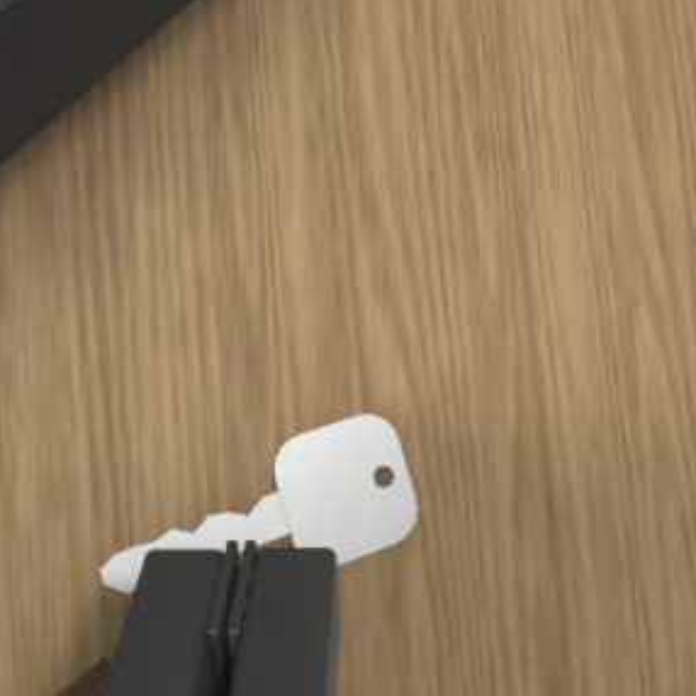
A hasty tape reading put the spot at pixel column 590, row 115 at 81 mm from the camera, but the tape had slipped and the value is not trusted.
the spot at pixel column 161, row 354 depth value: 173 mm
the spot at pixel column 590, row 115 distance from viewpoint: 204 mm
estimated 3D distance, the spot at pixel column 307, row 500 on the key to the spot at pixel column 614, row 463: 65 mm
